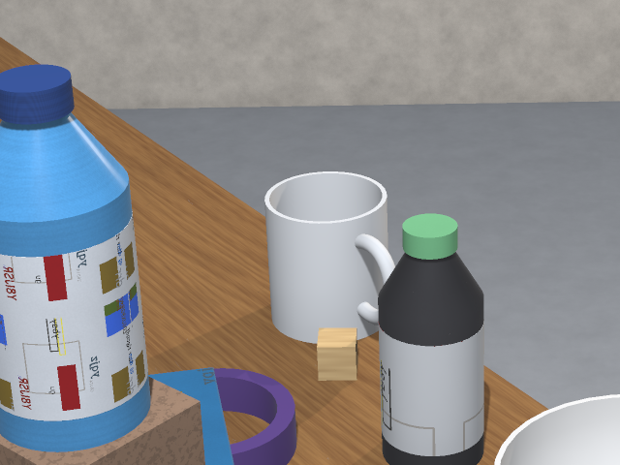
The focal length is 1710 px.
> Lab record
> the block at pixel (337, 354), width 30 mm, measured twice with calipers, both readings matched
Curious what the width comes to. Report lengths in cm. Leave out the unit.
3
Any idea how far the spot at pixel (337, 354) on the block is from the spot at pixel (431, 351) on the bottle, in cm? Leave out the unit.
16.8
